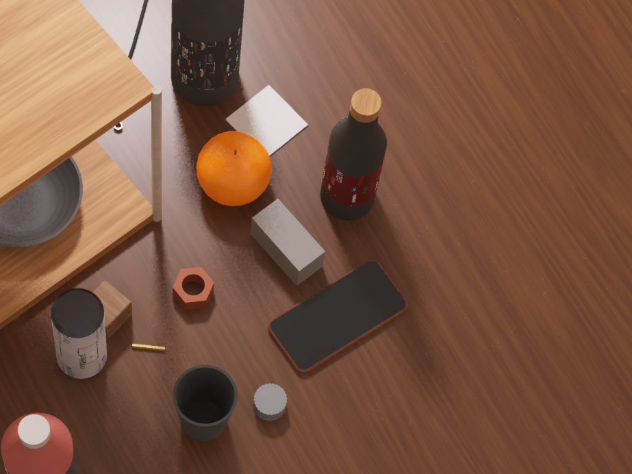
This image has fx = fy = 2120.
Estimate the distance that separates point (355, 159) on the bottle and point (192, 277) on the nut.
0.23 metres
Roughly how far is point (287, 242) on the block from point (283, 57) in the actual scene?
0.25 metres
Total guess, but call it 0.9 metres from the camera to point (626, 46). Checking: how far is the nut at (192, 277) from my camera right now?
2.27 metres
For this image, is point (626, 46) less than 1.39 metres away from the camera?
Nope
